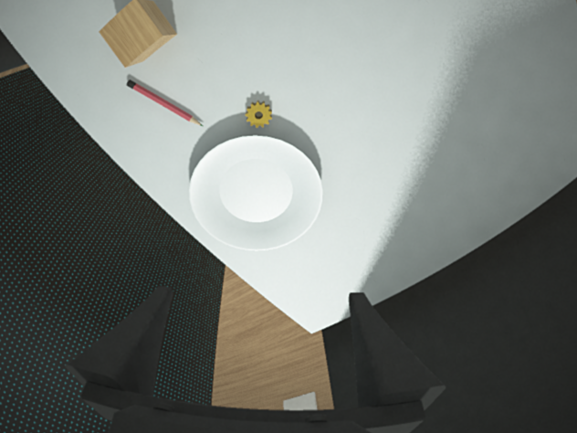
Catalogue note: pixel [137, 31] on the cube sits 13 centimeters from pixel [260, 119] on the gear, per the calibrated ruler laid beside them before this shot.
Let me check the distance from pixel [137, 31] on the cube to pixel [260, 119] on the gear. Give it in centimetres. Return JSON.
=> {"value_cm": 13}
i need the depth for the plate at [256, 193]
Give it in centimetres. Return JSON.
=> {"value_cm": 30.6}
